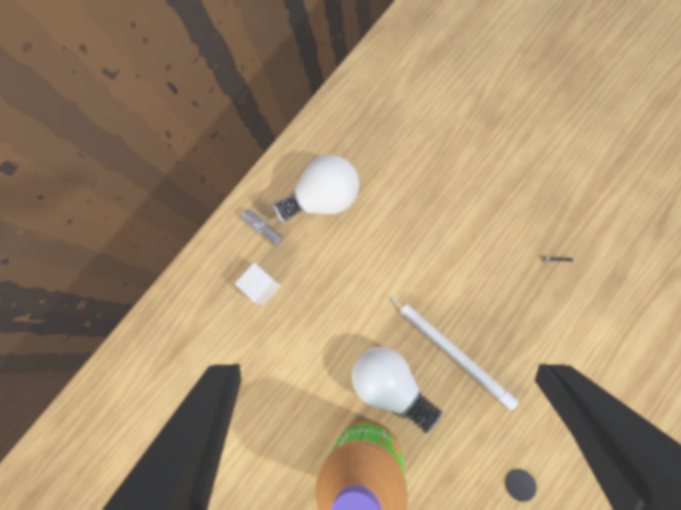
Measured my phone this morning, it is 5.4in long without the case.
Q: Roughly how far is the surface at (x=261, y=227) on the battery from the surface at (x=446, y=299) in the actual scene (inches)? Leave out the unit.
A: 7.9
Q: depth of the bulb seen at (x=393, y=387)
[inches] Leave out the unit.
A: 12.9
